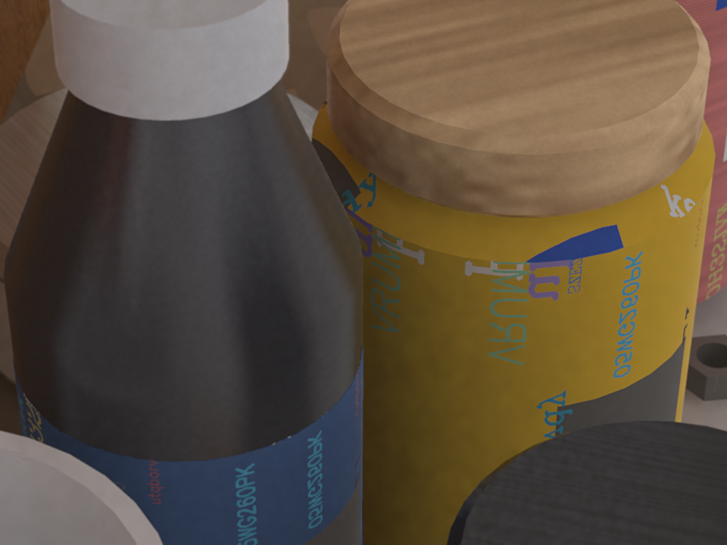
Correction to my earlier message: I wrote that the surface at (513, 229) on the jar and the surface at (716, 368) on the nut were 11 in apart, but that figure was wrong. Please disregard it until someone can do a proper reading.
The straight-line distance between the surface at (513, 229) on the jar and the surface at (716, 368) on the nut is 5.3 in.
